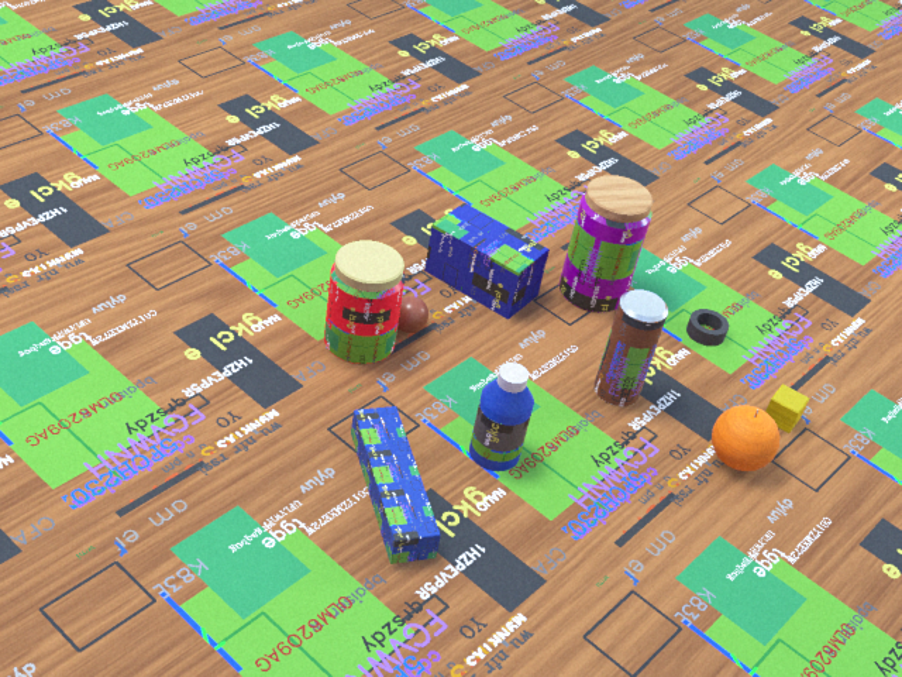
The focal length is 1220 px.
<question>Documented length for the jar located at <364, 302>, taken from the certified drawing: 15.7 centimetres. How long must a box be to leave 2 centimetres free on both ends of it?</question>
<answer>19.7 centimetres</answer>
